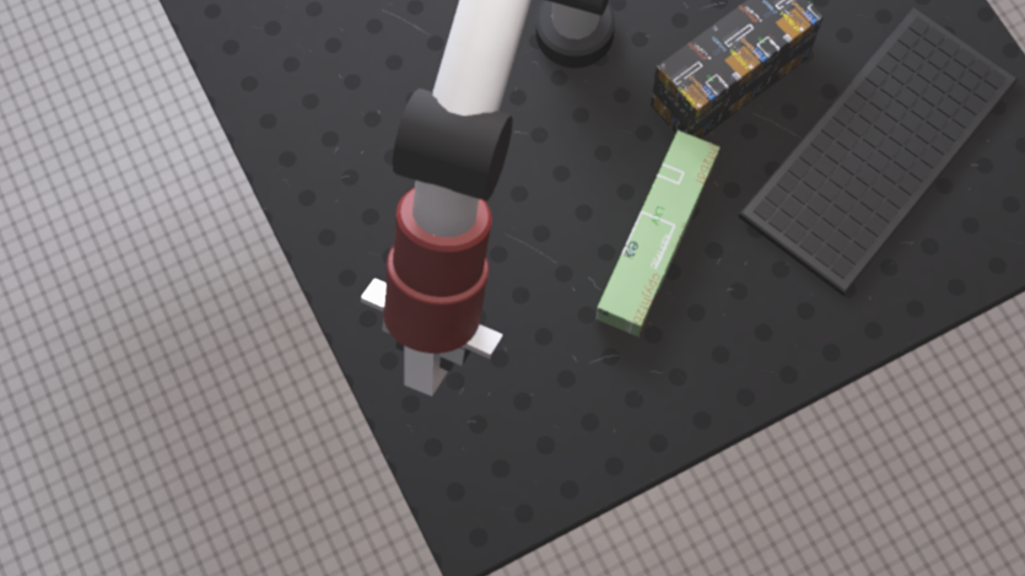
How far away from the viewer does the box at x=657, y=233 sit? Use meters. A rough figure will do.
1.4 metres
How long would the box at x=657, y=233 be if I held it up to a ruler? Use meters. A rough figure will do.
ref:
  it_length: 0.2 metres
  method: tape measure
0.2 metres
